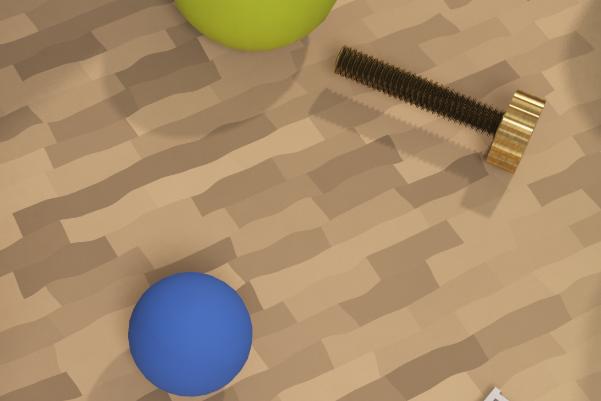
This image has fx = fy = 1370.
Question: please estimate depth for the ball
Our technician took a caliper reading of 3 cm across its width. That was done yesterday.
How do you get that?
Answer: Physical span ~ 3.0 cm (as stated)
Edge pixels: (134, 306), (245, 362)
Span in the image = sqrt((245 - 134)**2 + (362 - 306)**2) = 124 px
Distance = focal length * physical span / span in the image = 1370 * 3.0 / 124 = 33.1 cm
